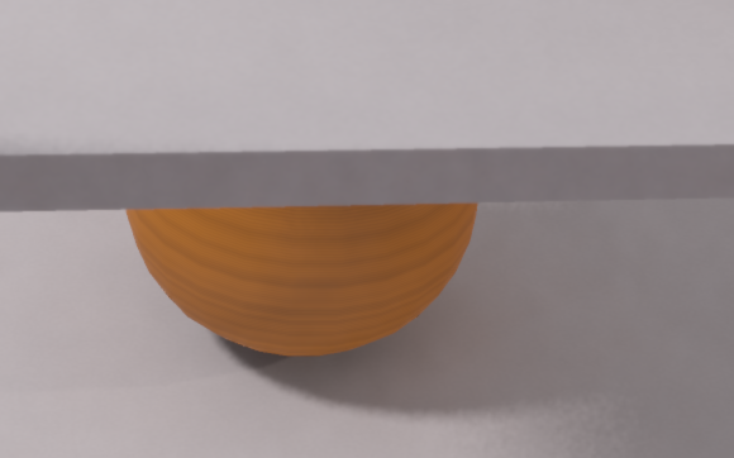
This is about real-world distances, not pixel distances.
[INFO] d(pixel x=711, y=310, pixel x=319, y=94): 209 millimeters
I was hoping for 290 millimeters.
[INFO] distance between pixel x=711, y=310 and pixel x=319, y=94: 209 millimeters
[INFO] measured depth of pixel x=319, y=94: 232 millimeters
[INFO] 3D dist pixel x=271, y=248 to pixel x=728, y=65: 145 millimeters
